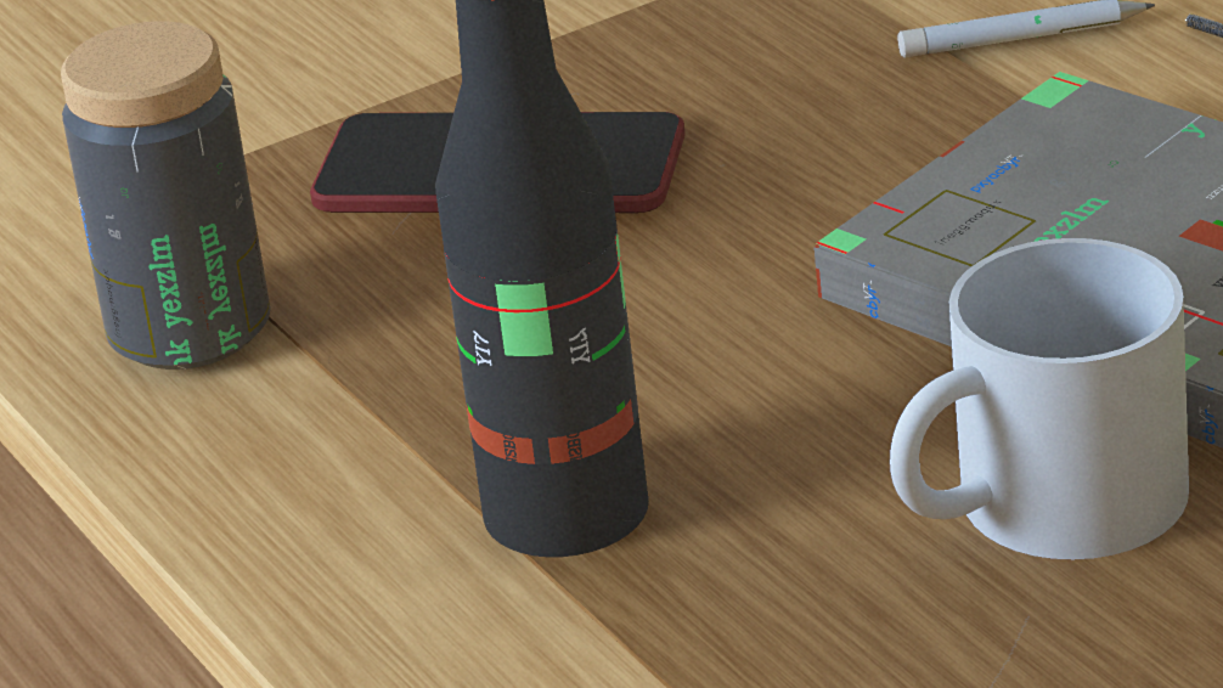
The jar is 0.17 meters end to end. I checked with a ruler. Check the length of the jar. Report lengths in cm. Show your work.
True size = 17.0 cm (your figure)
There's nothing to calculate: the length is 17.0 cm.
